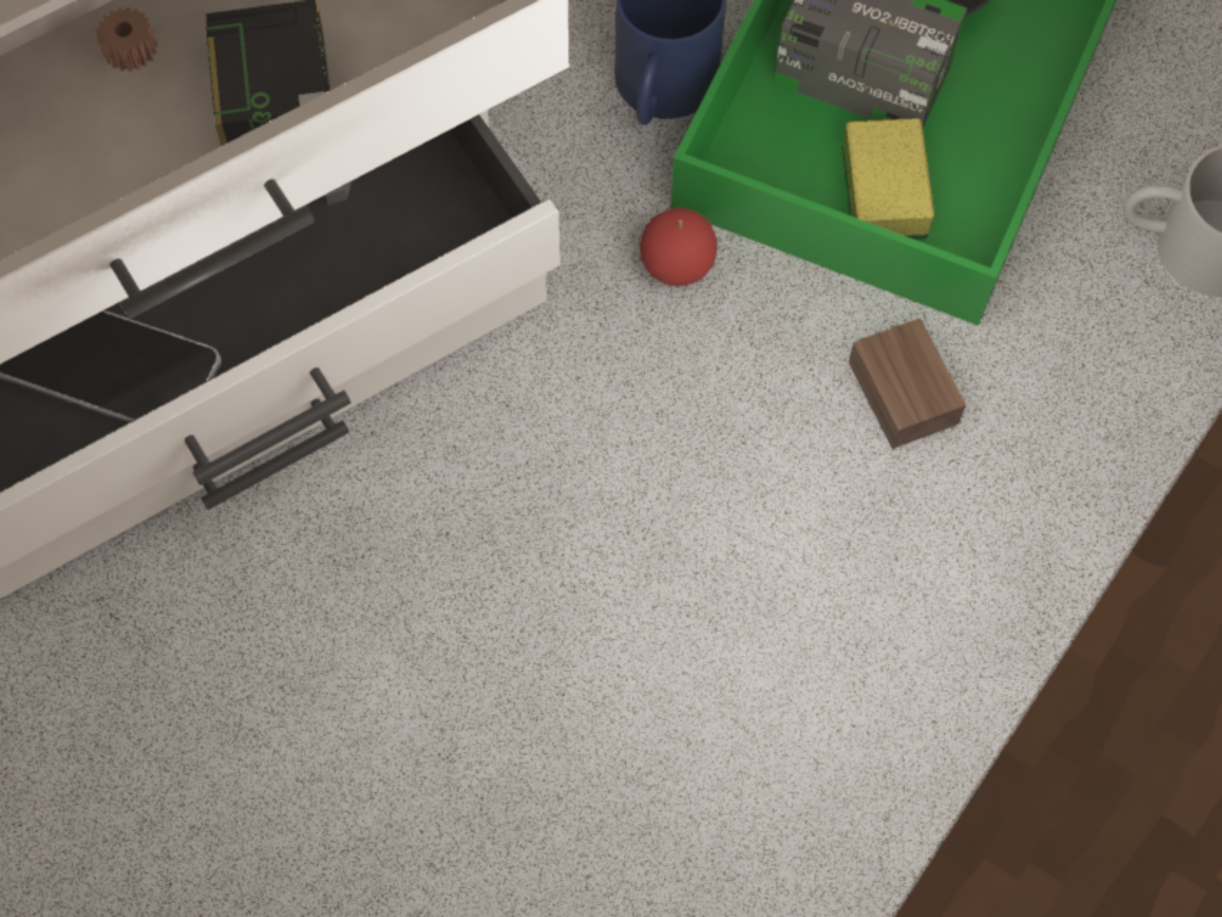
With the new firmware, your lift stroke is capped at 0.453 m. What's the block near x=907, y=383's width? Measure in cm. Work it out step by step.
Depth ≈ 151.1 cm
Endpoints: (868, 402), (943, 364)
Size in pixels = √((943 − 868)² + (402 − 364)²) = 84 px
Focal length ≈ 2010 px
Actual size = depth × size in pixels / focal length = 151.1 × 84 / 2010 = 6.3 cm
